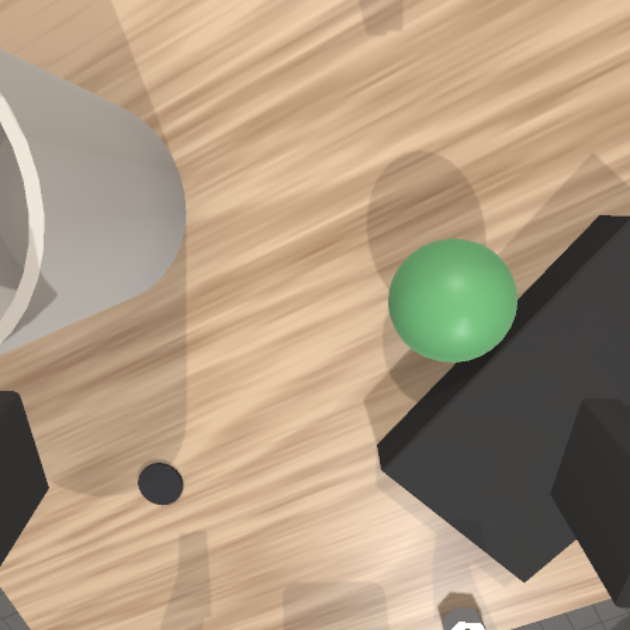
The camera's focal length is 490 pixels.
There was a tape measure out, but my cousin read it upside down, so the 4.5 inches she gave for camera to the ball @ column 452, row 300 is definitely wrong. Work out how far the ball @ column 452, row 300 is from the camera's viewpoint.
5.5 inches.
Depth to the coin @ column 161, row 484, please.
7.9 inches.
